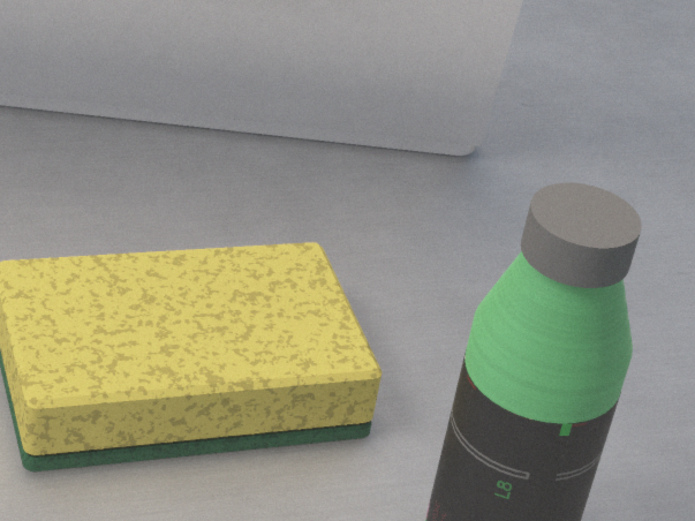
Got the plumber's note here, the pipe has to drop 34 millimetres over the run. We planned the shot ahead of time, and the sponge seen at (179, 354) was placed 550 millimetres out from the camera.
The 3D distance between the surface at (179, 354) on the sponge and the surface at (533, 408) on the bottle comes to 133 millimetres.
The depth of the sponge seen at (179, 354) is 550 millimetres.
